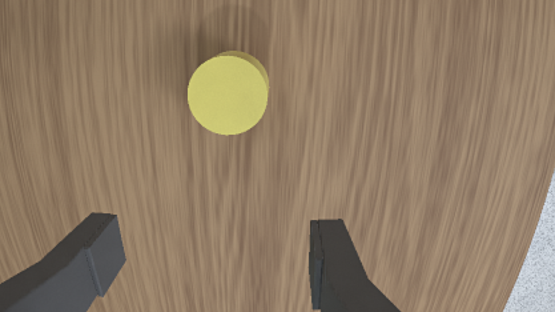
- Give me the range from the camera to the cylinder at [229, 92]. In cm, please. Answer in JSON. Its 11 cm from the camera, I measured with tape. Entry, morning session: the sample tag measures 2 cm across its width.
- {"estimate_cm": 11}
